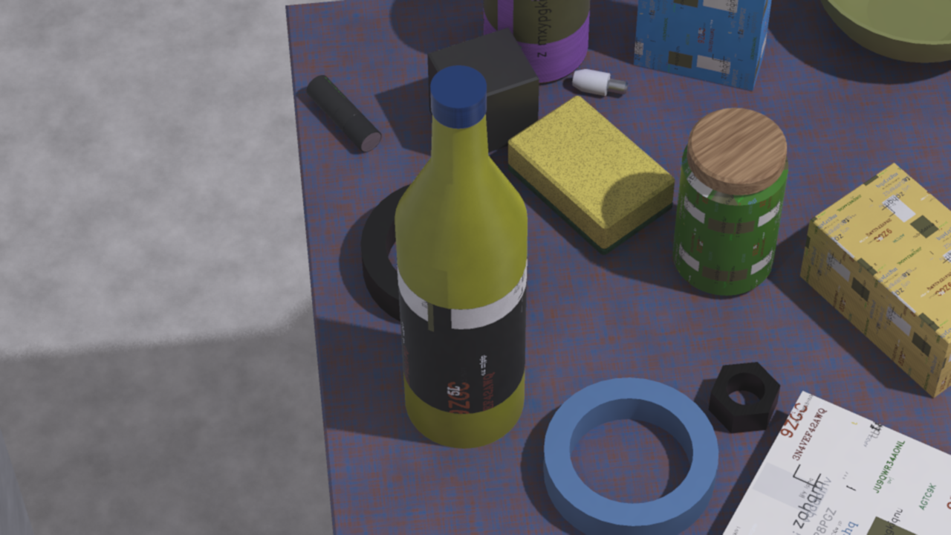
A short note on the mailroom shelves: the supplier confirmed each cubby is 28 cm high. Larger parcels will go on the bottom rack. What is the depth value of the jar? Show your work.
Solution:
Actual size ≈ 6.5 cm
Edges: (679, 195), (782, 208)
Apparent size = √((782 − 679)² + (208 − 195)²) = 104 px
Focal length ≈ 2320 px
Distance = focal length × actual size / apparent size = 2320 × 6.5 / 104 = 145.0 cm
